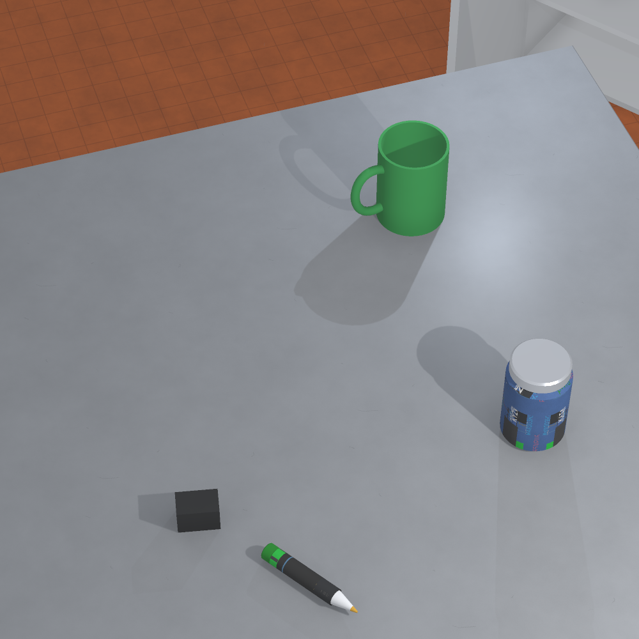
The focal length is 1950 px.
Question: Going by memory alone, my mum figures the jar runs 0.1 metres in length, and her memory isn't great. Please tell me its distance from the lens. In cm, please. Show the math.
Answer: Actual size ≈ 11.6 cm
Edge pixels: (529, 450), (543, 338)
Size in the image = sqrt((543 - 529)^2 + (450 - 338)^2) = 113 px
Depth = focal length * actual size / size in the image = 1950 * 11.6 / 113 = 200.2 cm
